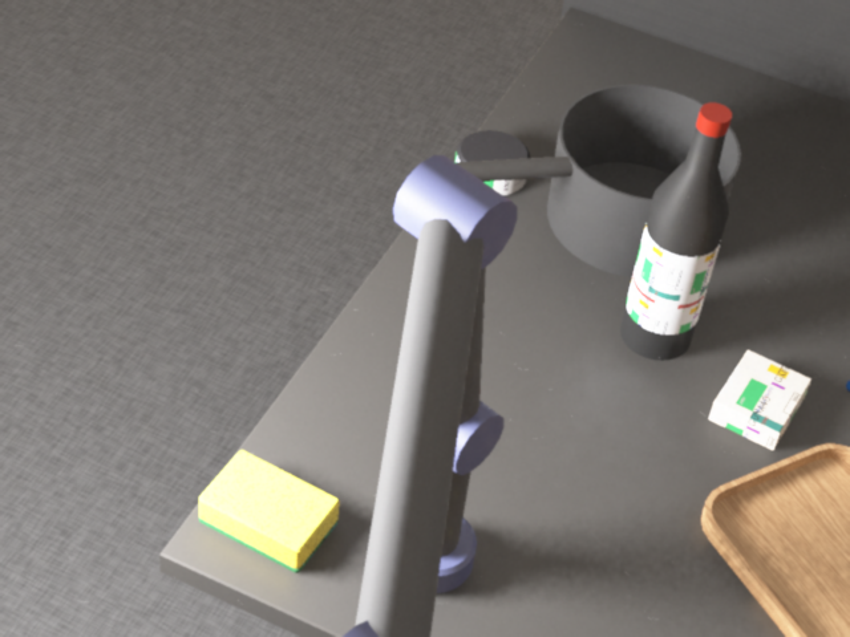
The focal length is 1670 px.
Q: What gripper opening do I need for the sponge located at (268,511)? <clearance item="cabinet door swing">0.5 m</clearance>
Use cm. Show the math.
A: Distance ≈ 154.3 cm
Opposite edges: (248, 547), (287, 474)
Size in pixels = sqrt((287 - 248)^2 + (547 - 474)^2) = 83 px
Physical size = distance * size in pixels / focal length = 154.3 * 83 / 1670 = 7.7 cm
